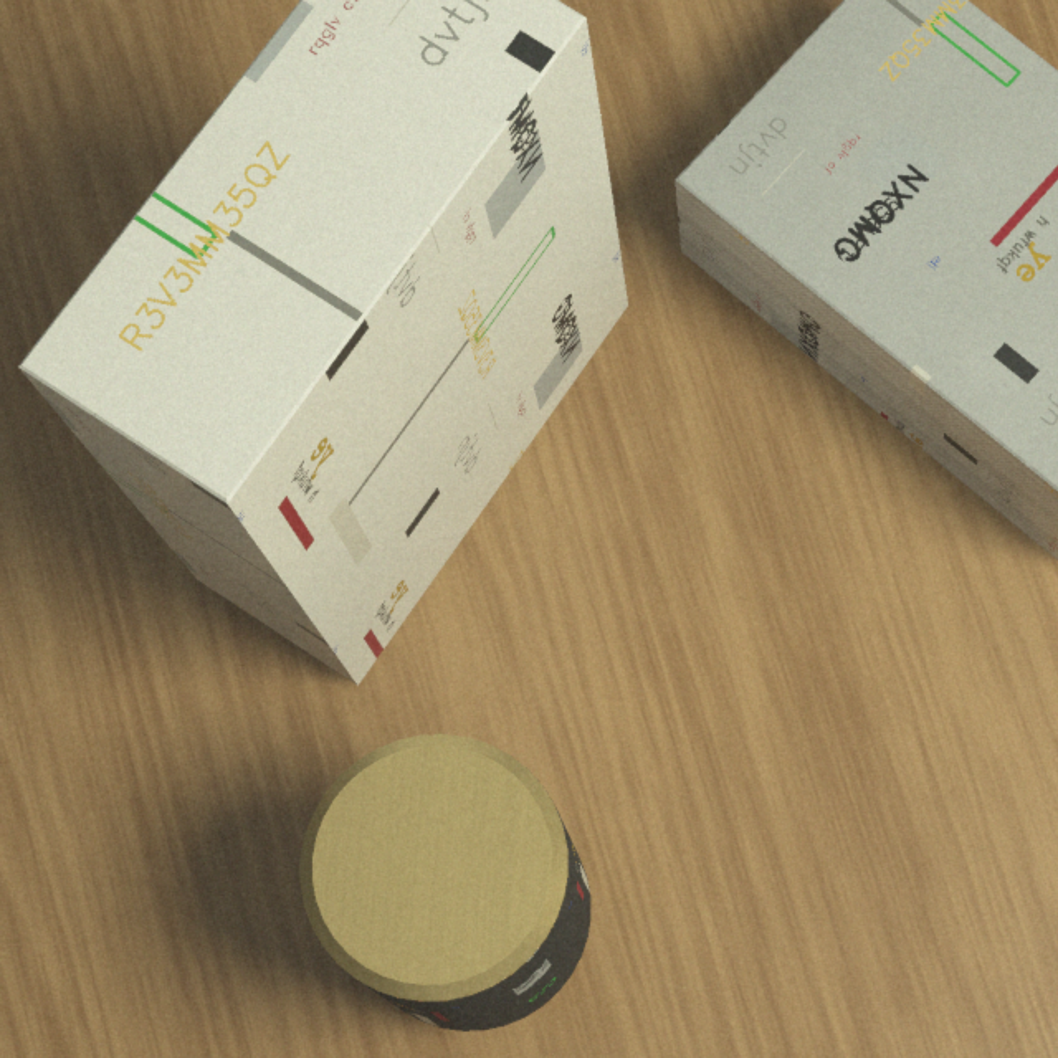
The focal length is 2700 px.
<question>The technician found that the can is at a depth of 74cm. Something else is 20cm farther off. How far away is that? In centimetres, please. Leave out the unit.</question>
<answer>94</answer>
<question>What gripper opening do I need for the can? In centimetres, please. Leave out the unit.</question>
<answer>7.3</answer>
